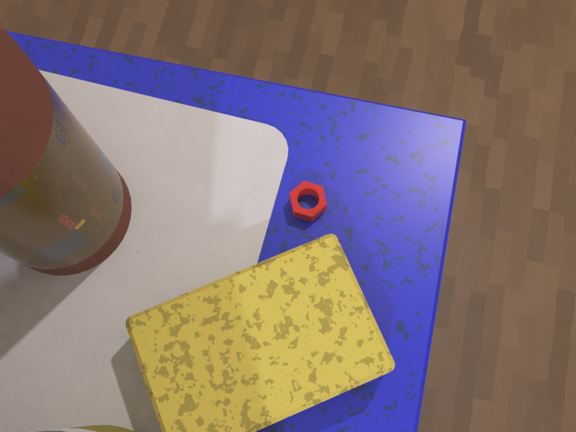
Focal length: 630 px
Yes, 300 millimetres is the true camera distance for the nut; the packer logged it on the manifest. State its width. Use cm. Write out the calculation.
Depth = 30.0 cm (from the question)
Edges: (291, 204), (324, 197)
Size in the image = √((324 - 291)² + (204 - 197)²) = 34 px
Real size = depth · size in the image / focal length = 30.0 · 34 / 630 = 1.6 cm
